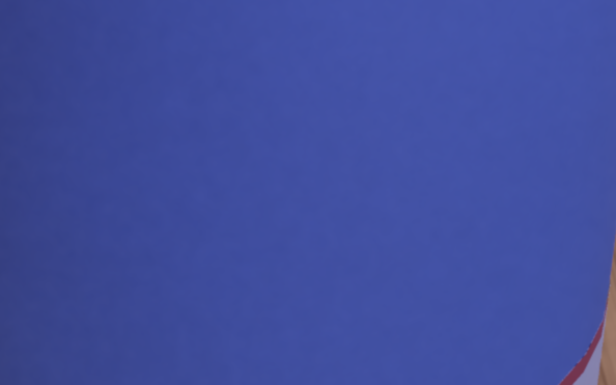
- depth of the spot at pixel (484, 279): 330 millimetres
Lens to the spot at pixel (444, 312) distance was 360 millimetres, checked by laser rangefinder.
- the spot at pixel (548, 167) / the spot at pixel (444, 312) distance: 21 millimetres
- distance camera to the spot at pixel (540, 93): 350 millimetres
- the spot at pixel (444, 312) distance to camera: 360 millimetres
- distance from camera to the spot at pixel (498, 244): 359 millimetres
